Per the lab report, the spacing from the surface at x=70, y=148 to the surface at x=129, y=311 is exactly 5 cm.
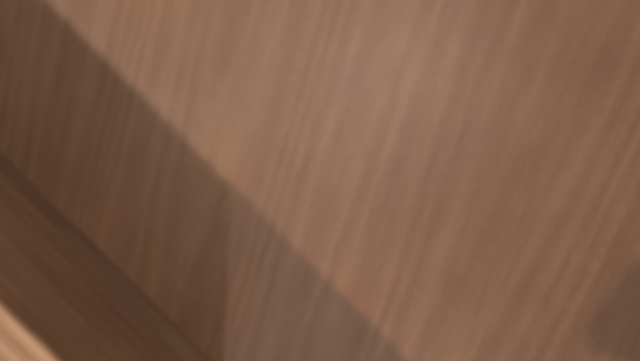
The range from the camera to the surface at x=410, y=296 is 23 cm.
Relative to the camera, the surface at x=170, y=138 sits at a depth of 24 cm.
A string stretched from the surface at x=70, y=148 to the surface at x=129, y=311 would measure 5 cm.
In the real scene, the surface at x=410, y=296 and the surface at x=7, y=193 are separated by 12 cm, point to point.
